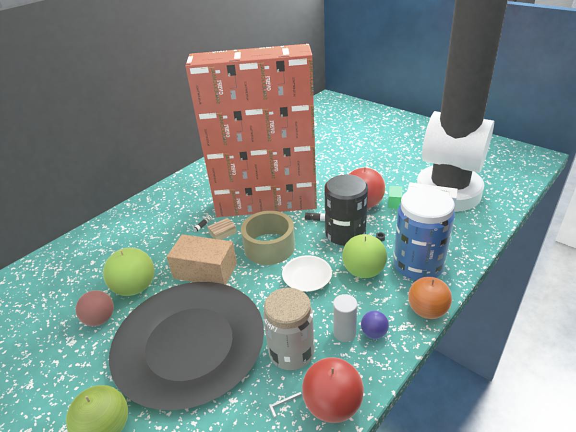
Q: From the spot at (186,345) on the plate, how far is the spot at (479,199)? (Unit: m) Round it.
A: 0.6
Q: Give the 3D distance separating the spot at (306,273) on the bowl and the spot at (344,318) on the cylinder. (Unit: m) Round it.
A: 0.16
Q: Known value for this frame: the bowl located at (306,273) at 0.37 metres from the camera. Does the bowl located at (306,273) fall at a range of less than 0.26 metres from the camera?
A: No.
